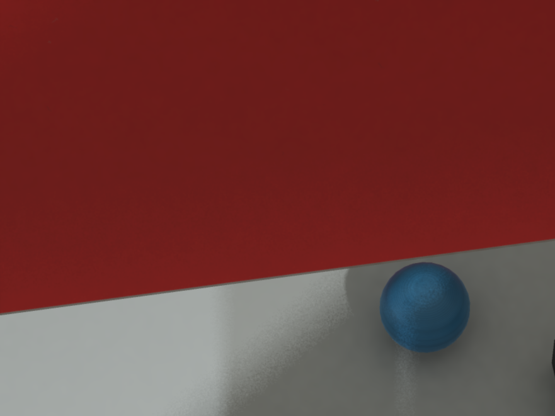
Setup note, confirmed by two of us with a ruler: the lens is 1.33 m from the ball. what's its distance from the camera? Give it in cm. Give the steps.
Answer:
Depth ≈ 133.0 cm (from the question)
So the depth is 133.0 cm.
